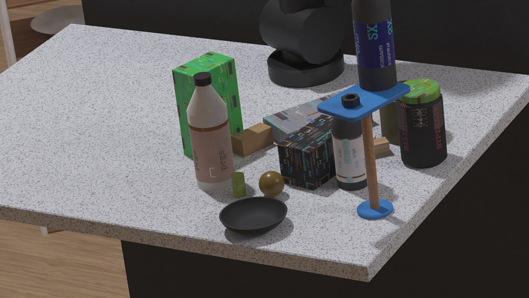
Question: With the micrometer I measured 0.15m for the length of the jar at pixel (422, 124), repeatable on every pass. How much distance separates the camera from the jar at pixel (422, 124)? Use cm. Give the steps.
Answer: Physical size = 15.0 cm, as given
Endpoints: (417, 78), (424, 168)
Size in pixels = sqrt((424 - 417)**2 + (168 - 78)**2) = 90 px
Focal length ~ 2020 px
Distance from the camera = focal length * physical size / size in pixels = 2020 * 15.0 / 90 = 336.7 cm
